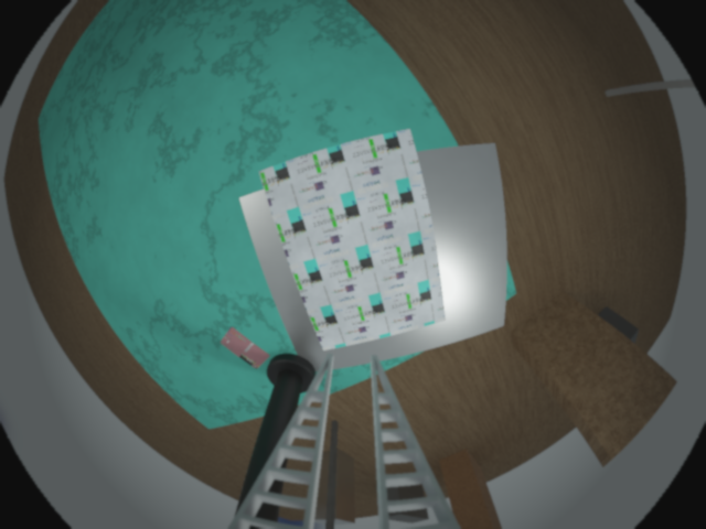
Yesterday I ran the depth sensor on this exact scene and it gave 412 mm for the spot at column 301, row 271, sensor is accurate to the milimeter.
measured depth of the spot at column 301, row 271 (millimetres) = 412
